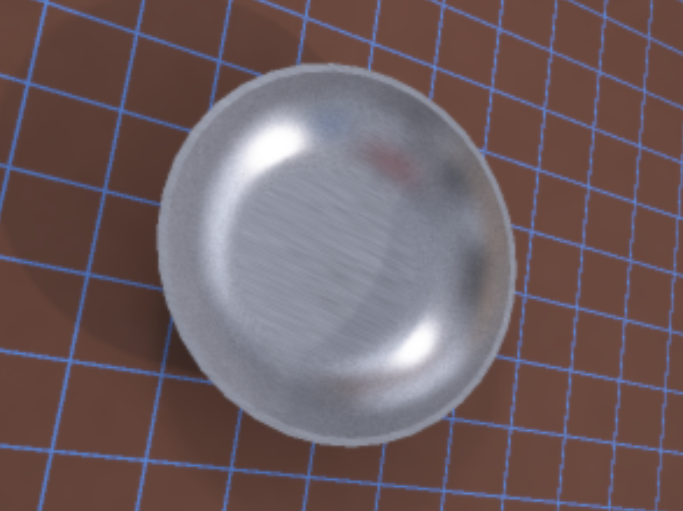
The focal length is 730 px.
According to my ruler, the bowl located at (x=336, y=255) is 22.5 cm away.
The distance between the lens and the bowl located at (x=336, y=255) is 22.5 cm.
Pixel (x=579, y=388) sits 25.5 cm from the camera.
